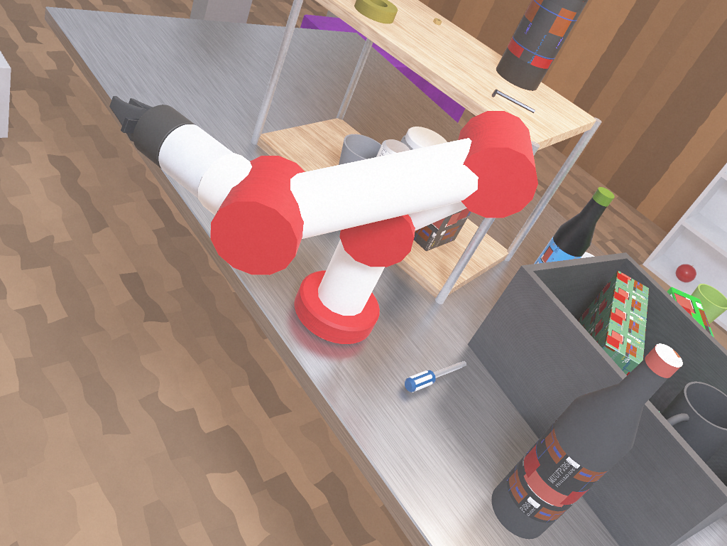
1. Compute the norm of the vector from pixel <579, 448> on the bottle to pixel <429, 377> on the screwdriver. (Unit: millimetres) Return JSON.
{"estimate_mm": 260}
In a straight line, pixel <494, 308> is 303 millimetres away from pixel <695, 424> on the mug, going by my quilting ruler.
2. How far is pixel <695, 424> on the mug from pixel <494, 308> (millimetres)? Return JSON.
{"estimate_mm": 303}
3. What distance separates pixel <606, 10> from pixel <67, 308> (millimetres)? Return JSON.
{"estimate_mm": 2753}
